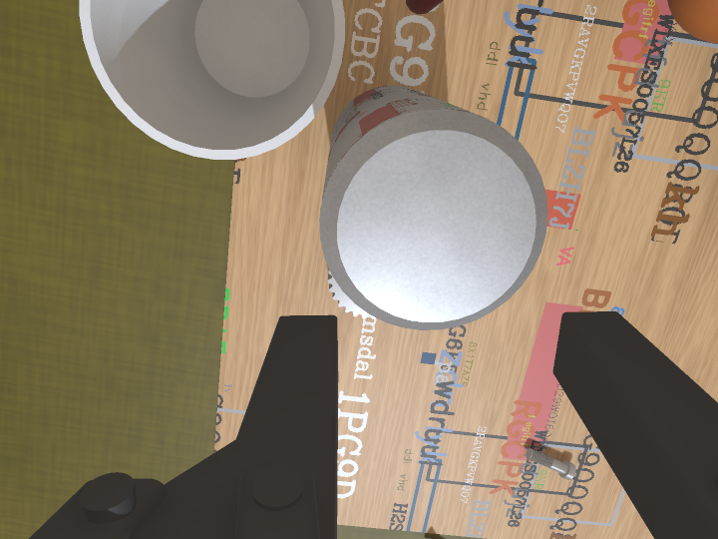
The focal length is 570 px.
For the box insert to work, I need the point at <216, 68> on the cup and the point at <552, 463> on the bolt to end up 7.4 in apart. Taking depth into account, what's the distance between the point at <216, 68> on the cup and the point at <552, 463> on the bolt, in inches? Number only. 10.2
